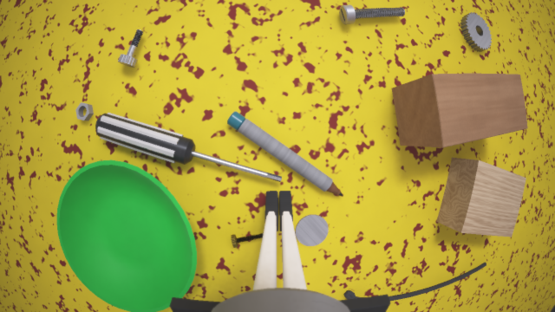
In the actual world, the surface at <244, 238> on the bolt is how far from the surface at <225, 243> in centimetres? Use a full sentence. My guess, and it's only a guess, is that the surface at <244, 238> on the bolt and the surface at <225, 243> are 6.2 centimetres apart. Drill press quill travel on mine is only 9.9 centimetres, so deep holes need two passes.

The distance from the surface at <244, 238> on the bolt to the surface at <225, 243> is 1.6 centimetres.

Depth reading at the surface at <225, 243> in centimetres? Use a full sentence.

The range from the camera to the surface at <225, 243> is 18.3 centimetres.

